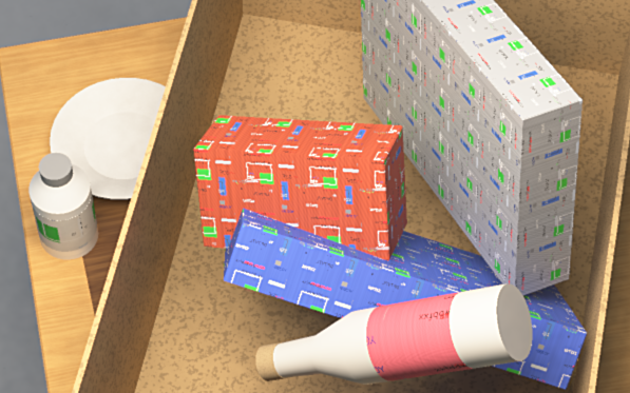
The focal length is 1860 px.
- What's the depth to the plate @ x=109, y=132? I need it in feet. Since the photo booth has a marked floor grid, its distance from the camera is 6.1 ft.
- 6.1 ft
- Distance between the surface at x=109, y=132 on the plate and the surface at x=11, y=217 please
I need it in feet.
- 2.9 ft
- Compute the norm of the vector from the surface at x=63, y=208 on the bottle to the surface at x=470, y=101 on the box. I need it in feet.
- 1.4 ft
